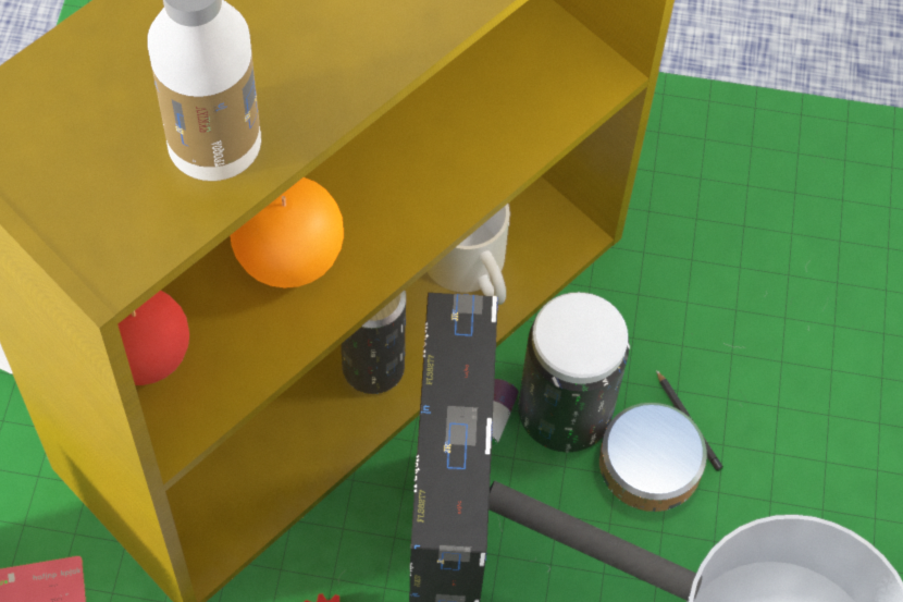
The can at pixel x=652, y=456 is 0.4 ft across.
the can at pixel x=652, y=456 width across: 0.4 ft
